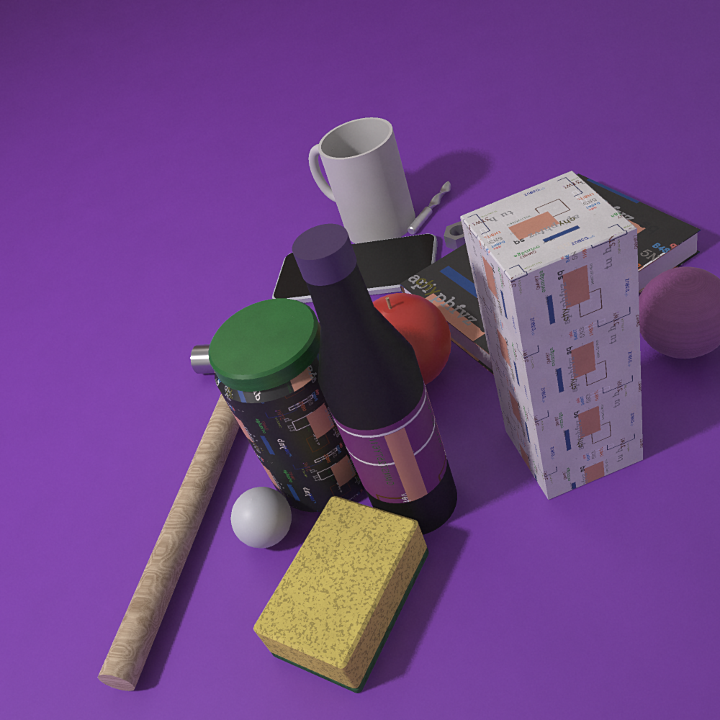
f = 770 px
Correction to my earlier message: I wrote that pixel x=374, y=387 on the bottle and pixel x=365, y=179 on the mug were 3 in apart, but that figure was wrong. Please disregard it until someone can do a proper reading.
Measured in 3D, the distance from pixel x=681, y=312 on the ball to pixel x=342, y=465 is 10.1 in.
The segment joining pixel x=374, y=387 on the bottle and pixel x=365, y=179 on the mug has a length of 13.8 in.
